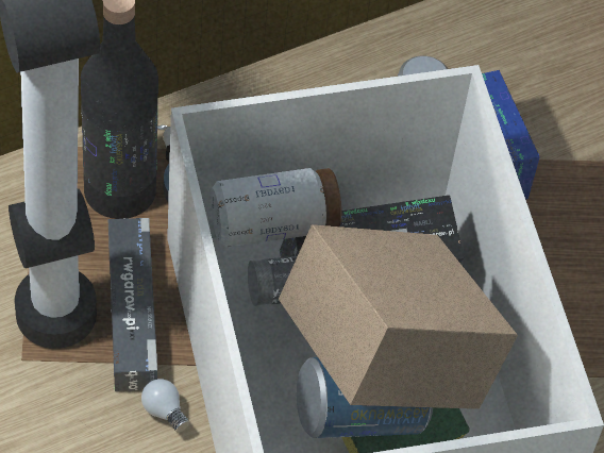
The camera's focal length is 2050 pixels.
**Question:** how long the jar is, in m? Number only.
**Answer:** 0.12

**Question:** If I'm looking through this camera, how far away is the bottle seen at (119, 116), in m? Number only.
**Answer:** 1.99

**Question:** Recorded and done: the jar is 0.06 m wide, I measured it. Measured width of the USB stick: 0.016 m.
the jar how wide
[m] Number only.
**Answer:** 0.06

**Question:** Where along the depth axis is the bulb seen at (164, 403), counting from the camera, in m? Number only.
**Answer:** 1.91

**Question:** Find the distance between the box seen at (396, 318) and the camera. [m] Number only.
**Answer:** 1.7

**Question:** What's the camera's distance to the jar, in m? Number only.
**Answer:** 1.86

